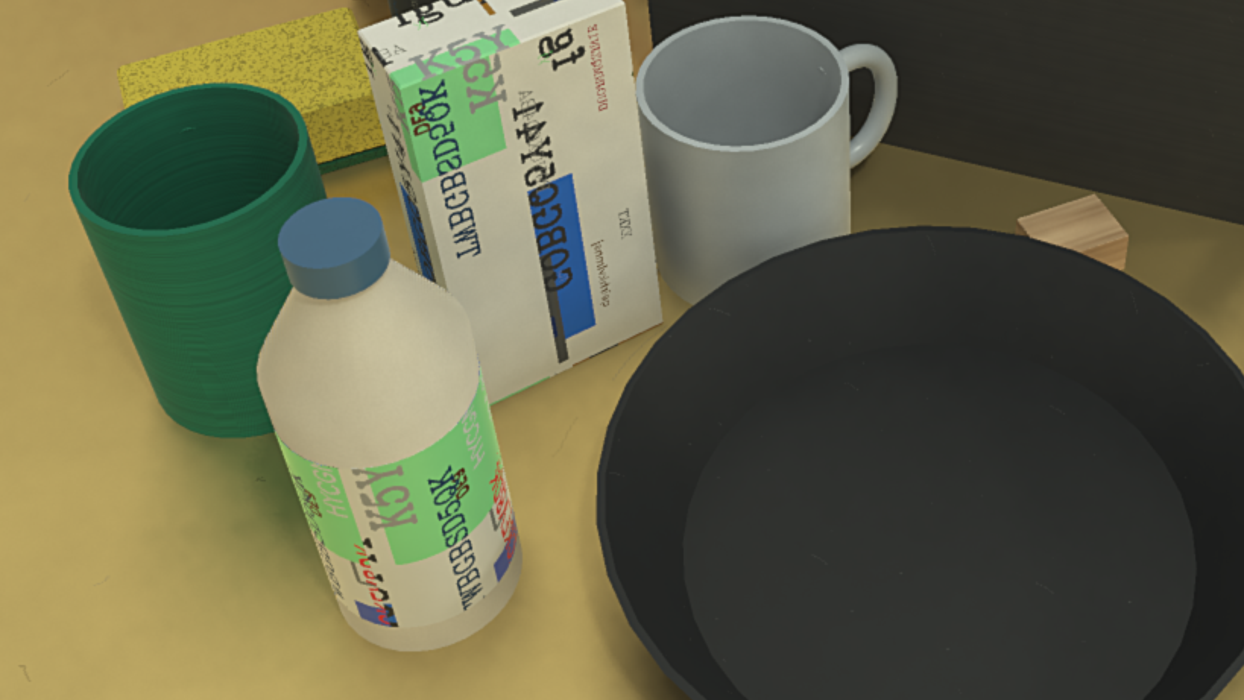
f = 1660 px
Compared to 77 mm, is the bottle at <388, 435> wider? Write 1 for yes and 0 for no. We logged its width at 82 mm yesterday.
1

